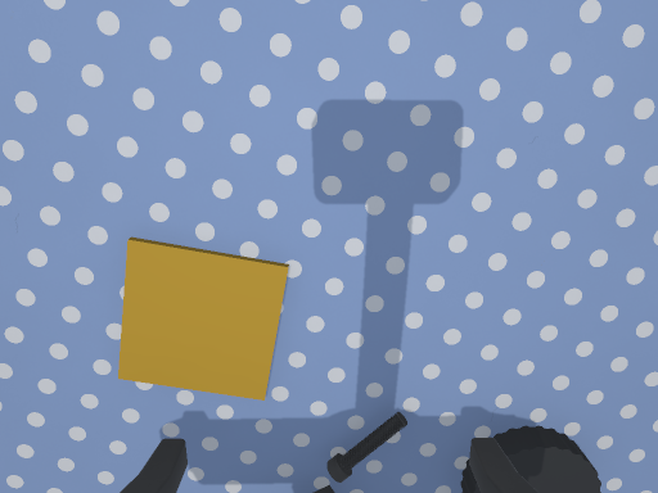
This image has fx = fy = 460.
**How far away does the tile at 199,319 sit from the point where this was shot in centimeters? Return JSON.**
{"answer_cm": 16.1}

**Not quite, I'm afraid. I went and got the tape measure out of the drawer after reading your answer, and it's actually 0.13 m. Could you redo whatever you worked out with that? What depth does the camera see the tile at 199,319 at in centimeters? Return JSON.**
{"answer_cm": 13}

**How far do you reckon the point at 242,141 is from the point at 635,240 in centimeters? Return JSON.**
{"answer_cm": 11.2}

